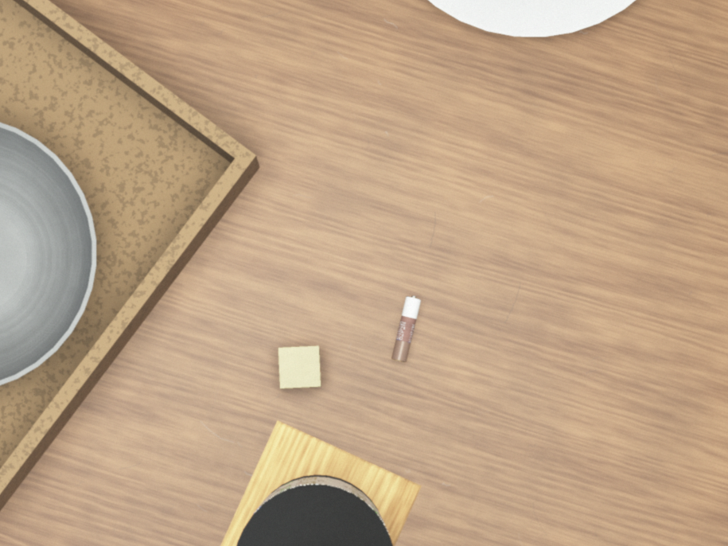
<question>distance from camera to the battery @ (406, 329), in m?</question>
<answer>about 1.55 m</answer>
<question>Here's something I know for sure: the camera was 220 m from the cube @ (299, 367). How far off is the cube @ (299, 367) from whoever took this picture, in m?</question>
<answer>It looks closer to 1.53 m, so I'd double-check that 220 m.</answer>
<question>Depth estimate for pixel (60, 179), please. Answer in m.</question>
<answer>about 1.51 m</answer>
